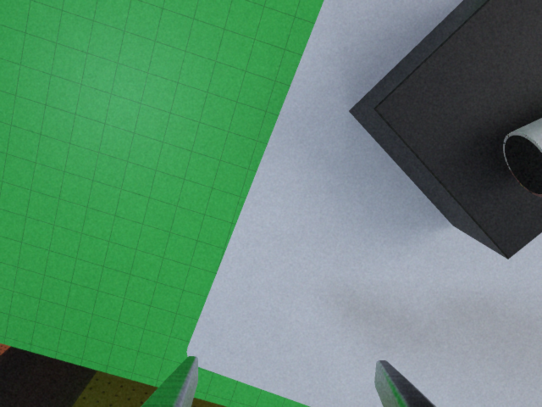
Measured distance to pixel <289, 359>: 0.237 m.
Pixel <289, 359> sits 0.237 m from the camera.
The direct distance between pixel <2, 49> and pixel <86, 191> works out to 0.085 m.
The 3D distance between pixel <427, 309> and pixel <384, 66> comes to 0.144 m.
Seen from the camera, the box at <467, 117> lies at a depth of 0.15 m.
